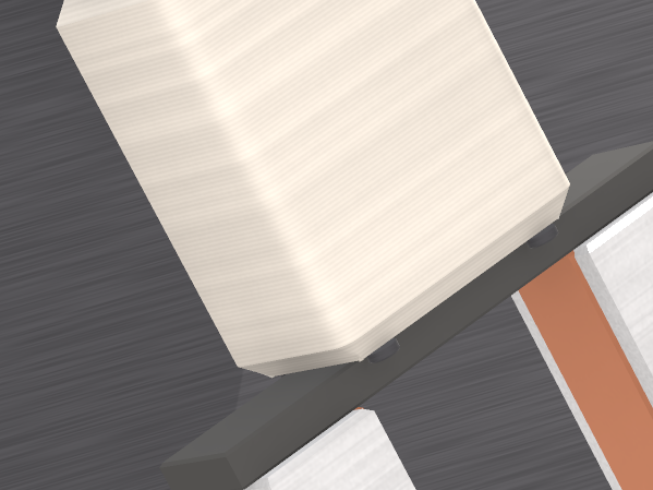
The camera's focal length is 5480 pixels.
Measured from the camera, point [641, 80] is 126.4 centimetres away.
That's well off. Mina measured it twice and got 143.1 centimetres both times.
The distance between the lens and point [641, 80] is 143.1 centimetres.
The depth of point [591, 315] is 91.3 centimetres.
